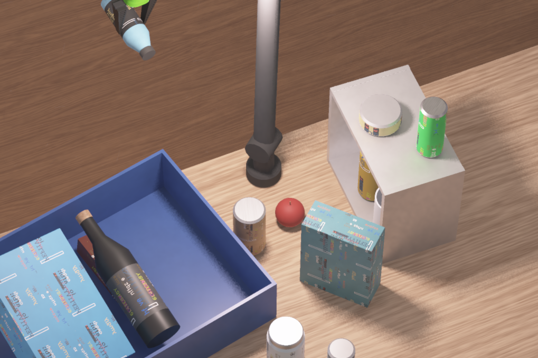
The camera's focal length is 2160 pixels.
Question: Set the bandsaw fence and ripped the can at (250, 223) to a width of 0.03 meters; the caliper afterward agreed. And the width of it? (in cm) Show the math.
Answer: Actual size = 3.0 cm (as stated)
There's nothing to calculate: the width is 3.0 cm.
